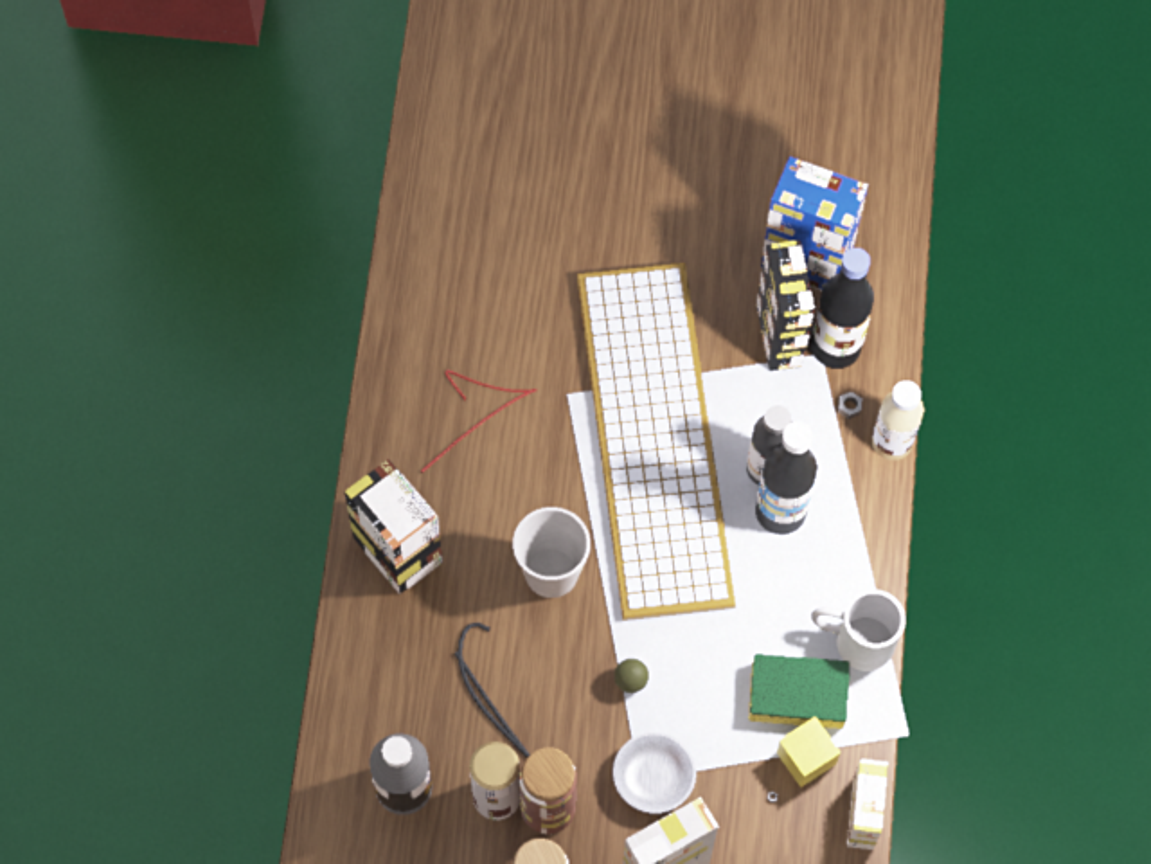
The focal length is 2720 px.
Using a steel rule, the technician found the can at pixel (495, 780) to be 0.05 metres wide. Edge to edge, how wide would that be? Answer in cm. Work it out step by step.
Actual span = 5.0 cm (your figure)
No estimate is needed, so the answer is 5.0 cm.
